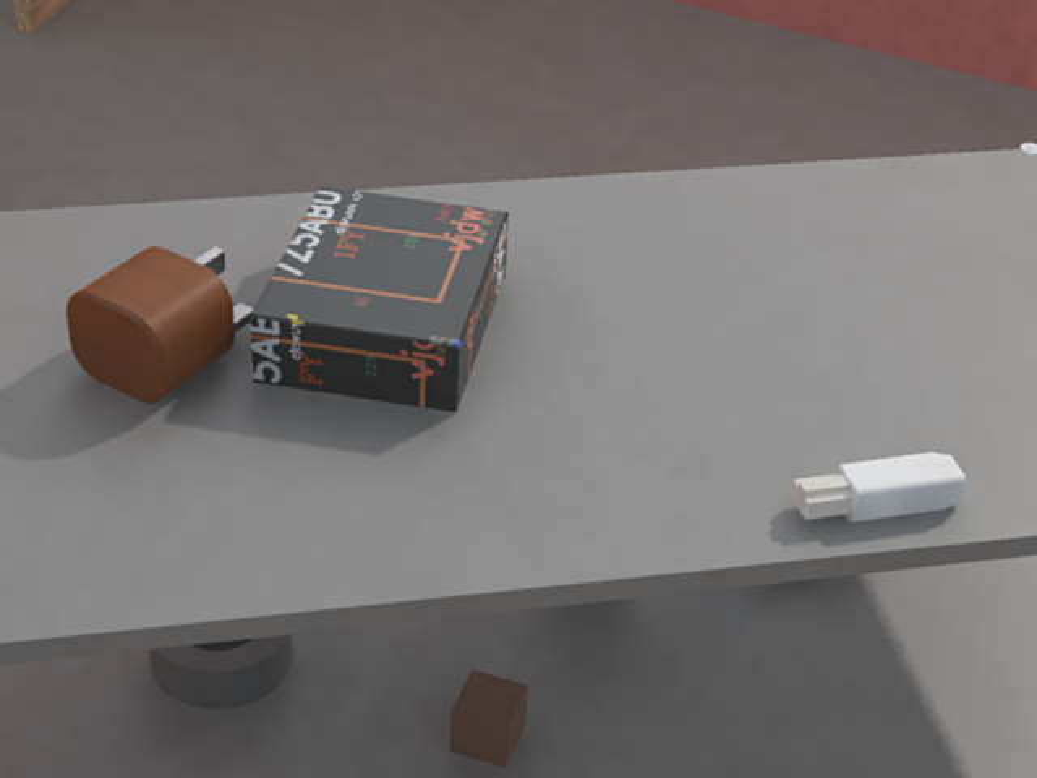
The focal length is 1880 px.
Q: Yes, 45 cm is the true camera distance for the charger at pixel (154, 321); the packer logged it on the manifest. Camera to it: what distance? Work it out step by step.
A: Distance from the camera = 45.0 cm, as given
No estimate is needed, so the answer is 45.0 cm.
